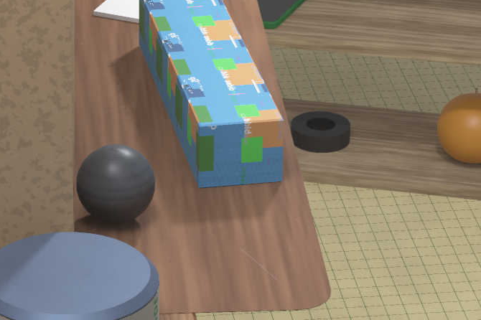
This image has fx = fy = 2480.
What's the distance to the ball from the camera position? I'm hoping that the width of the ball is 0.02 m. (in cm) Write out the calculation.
Actual span ≈ 3.9 cm
Opposite edges: (87, 156), (143, 211)
Apparent span = sqrt((143 - 87)^2 + (211 - 156)^2) = 78 px
Depth = focal length * actual span / apparent span = 2480 * 3.9 / 78 = 124.0 cm
